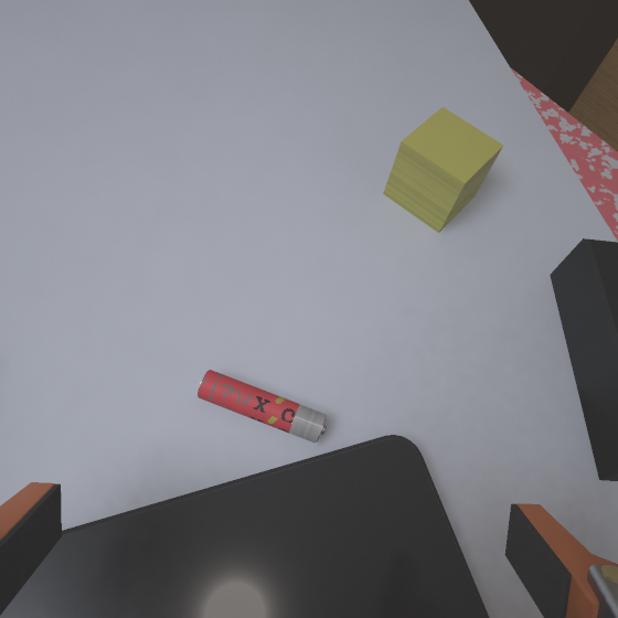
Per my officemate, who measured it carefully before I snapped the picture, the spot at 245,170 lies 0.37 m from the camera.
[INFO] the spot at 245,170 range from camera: 0.37 m.
